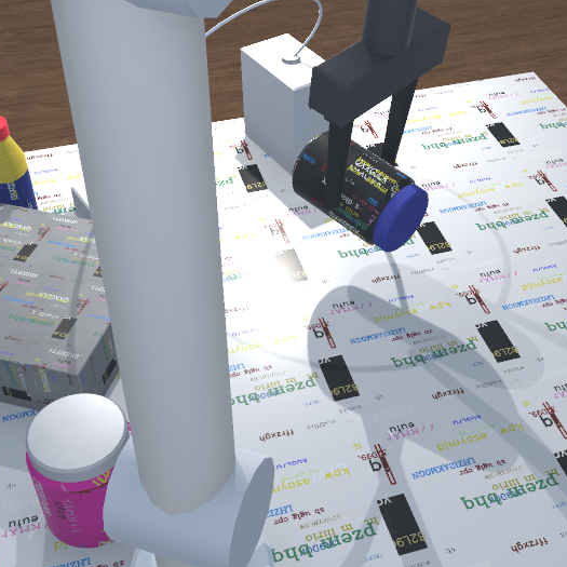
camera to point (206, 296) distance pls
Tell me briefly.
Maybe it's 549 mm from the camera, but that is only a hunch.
465 mm or so.

